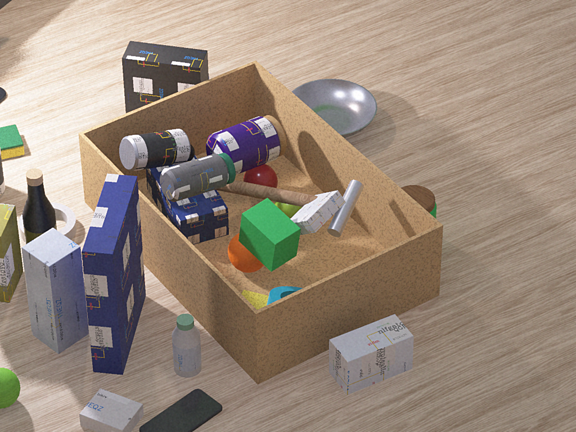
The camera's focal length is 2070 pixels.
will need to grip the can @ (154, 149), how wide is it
6 centimetres
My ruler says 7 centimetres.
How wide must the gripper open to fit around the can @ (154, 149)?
7 centimetres
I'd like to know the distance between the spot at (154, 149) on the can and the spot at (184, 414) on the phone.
61 centimetres
